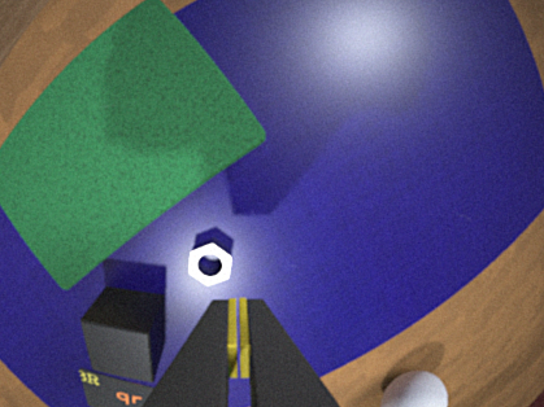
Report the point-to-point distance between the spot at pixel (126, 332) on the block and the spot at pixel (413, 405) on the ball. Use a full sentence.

A straight line from the spot at pixel (126, 332) on the block to the spot at pixel (413, 405) on the ball would be 18.8 cm long.

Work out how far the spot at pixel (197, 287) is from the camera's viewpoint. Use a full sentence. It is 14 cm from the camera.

Measured from the camera, the spot at pixel (197, 287) is 14 cm away.

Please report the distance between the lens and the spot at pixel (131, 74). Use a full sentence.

The distance between the lens and the spot at pixel (131, 74) is 8.3 cm.

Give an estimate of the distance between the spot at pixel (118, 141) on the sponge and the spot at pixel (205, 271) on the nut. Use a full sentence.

The direct distance between the spot at pixel (118, 141) on the sponge and the spot at pixel (205, 271) on the nut works out to 7.7 cm.

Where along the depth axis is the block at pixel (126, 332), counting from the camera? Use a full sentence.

The z-distance from the camera to the block at pixel (126, 332) is 10.2 cm.

